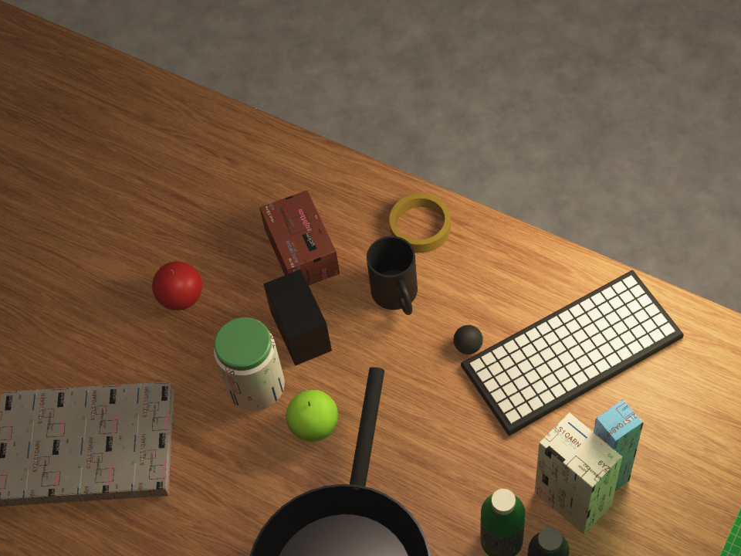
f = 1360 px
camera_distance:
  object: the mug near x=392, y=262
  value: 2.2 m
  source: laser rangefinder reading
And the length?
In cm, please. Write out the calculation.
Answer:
Depth ≈ 220.0 cm (your figure)
Edges: (389, 236), (394, 309)
Apparent span = sqrt((394 - 389)^2 + (309 - 236)^2) = 73 px
Real span = depth * apparent span / focal length = 220.0 * 73 / 1360 = 11.8 cm
